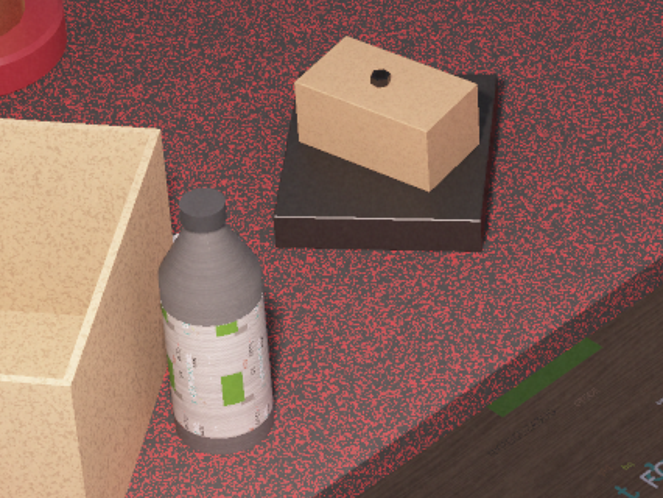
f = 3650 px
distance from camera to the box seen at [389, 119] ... 2.58 metres.
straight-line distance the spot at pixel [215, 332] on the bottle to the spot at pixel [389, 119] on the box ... 0.28 metres.
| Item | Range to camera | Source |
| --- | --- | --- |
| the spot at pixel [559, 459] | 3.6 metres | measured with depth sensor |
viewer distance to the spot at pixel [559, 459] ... 3.6 metres.
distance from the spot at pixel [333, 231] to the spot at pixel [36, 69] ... 0.31 metres.
